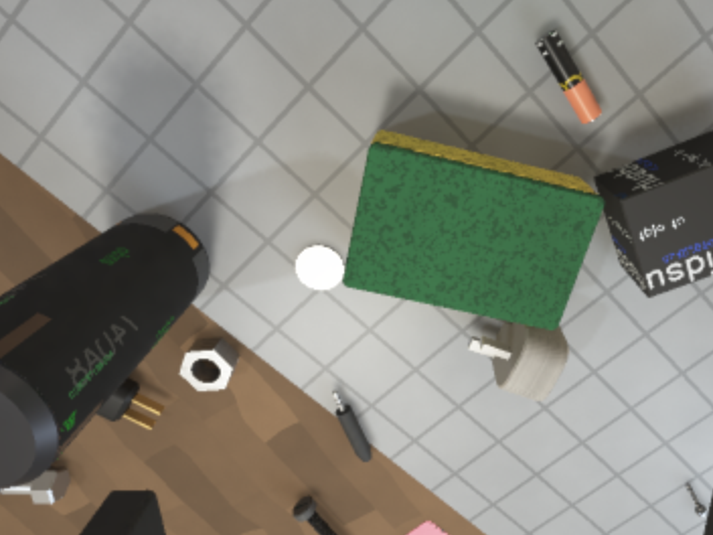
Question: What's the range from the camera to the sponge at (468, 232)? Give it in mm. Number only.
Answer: 235

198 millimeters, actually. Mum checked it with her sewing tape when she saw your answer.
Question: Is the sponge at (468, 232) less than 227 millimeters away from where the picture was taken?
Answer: Yes.

